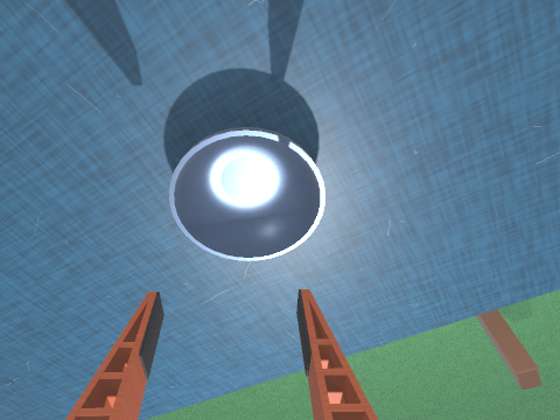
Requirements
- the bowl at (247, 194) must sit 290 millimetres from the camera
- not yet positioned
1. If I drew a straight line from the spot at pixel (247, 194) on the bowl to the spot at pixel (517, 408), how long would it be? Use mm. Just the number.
2694
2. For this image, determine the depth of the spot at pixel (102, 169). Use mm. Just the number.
227
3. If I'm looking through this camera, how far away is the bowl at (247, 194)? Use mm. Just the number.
240
